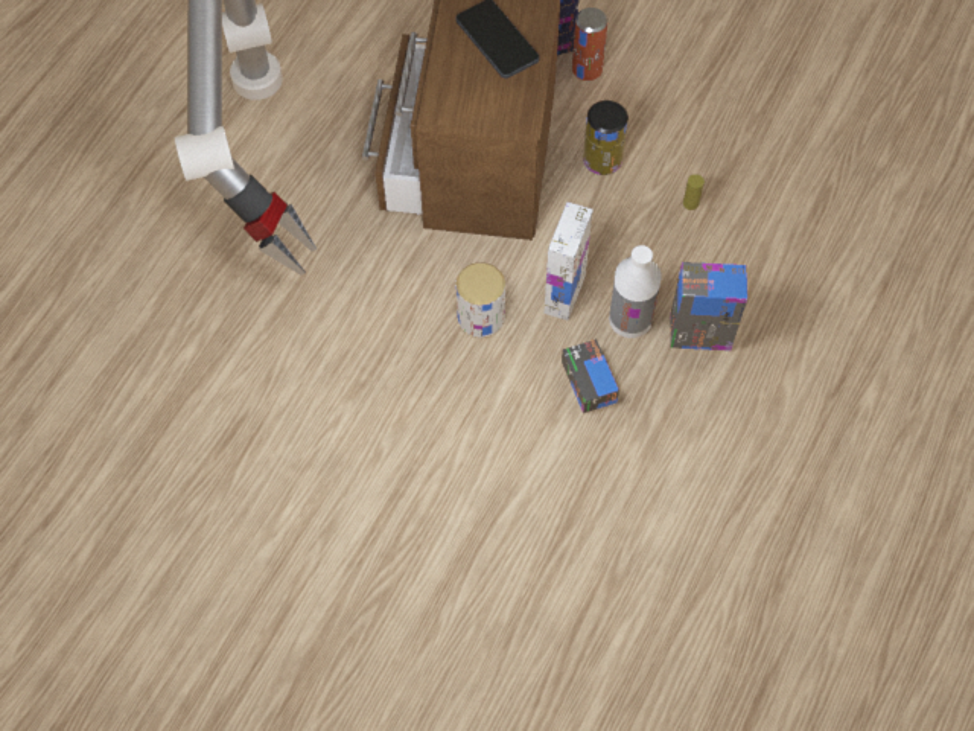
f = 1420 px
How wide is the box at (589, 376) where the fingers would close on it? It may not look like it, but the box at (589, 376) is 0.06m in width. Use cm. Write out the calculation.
Physical span = 6.0 cm (from the question)
No estimate is needed, so the answer is 6.0 cm.
